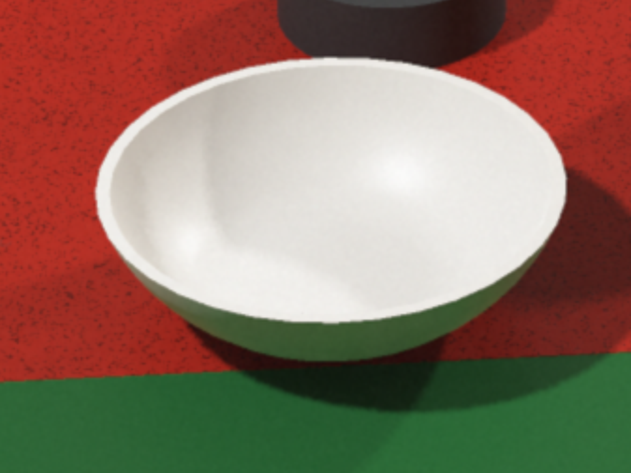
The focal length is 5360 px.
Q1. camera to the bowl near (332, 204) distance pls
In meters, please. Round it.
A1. 1.25

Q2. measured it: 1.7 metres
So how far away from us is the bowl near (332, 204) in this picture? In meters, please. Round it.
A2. 1.7

